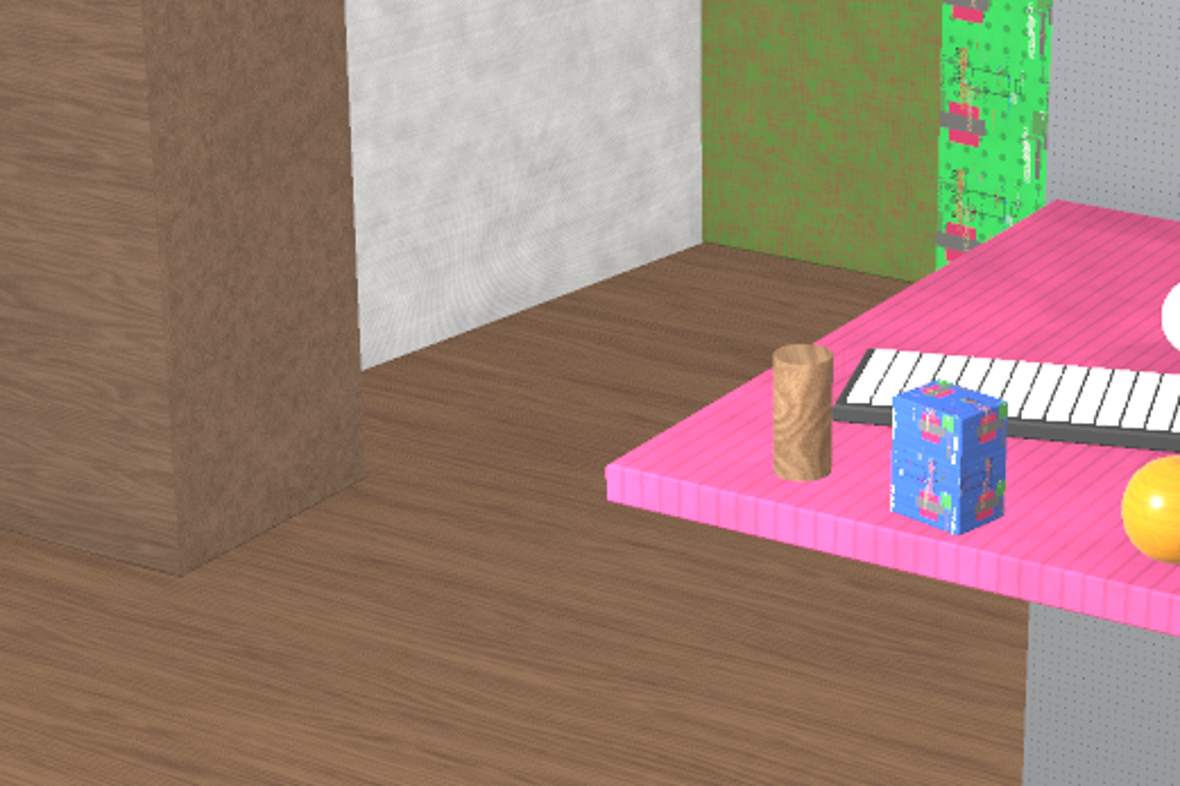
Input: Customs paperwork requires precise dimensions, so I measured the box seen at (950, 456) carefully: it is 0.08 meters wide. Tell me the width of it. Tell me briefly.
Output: 0.08 meters
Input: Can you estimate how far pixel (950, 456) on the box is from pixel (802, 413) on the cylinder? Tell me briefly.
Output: I get 0.14 meters.
